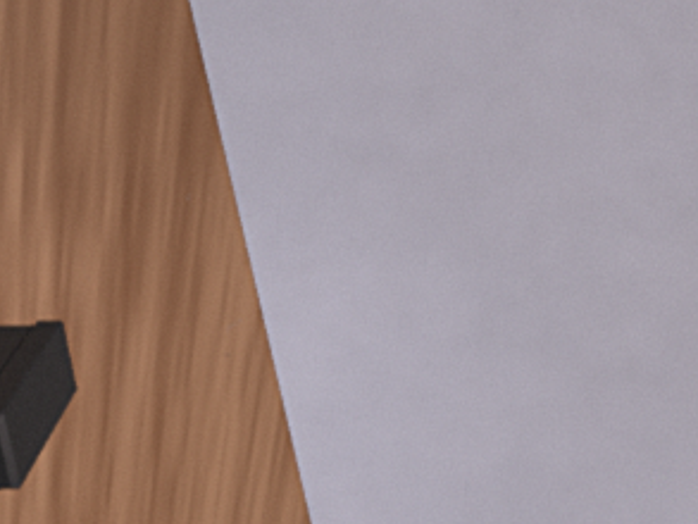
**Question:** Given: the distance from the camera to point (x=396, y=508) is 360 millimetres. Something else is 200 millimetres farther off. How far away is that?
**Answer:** 560 millimetres

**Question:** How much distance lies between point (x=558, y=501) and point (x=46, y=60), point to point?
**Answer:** Approximately 176 millimetres

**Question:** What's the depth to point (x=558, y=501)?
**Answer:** Approximately 353 millimetres

